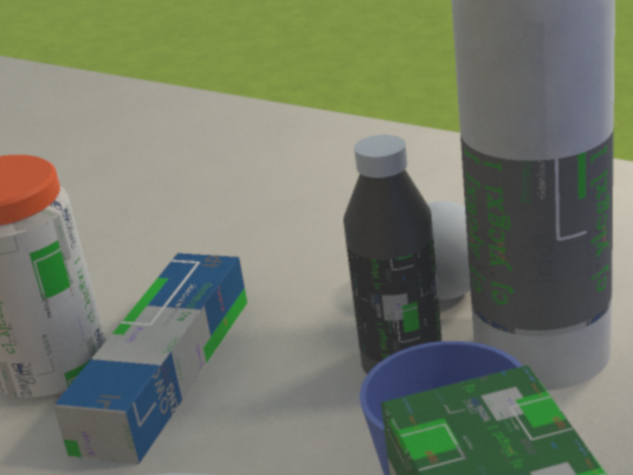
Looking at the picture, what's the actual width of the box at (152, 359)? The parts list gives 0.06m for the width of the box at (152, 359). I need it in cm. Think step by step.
True size: about 6.0 cm, as given
There's nothing to calculate: the width is 6.0 cm.
